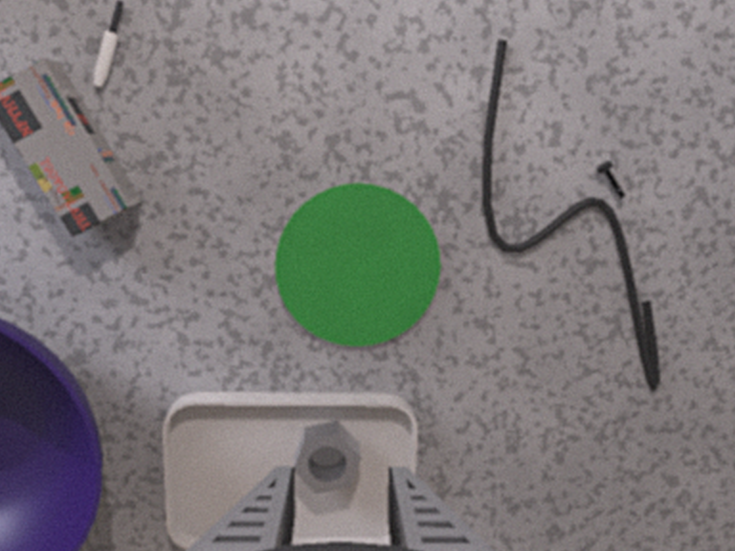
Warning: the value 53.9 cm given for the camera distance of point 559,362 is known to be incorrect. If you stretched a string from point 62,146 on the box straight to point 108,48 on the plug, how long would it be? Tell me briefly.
My estimate is 6.1 cm.
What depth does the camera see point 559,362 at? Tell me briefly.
44.9 cm from the camera.
